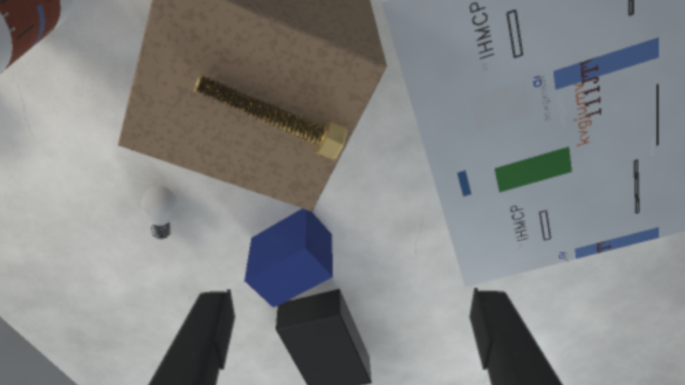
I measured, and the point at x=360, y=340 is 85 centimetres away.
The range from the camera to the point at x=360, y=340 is 85 centimetres.
